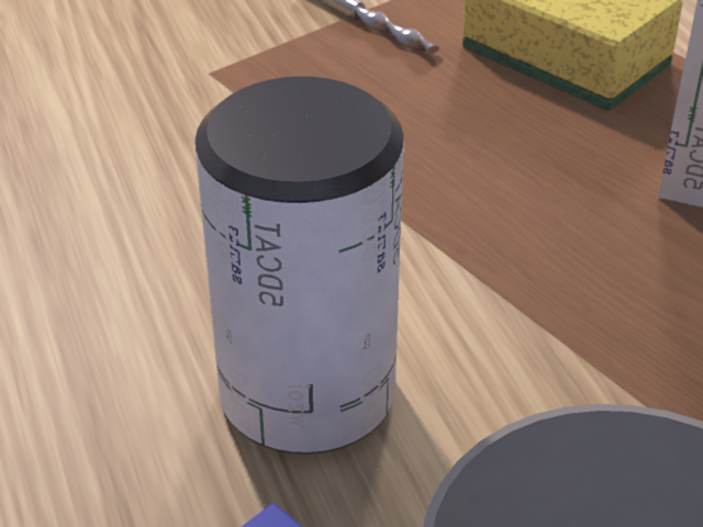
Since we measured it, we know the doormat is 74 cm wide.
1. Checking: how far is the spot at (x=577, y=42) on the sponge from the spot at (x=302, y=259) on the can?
about 27.4 cm
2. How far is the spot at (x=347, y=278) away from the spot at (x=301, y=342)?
about 2.9 cm
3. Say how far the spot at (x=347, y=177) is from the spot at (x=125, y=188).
about 22 cm
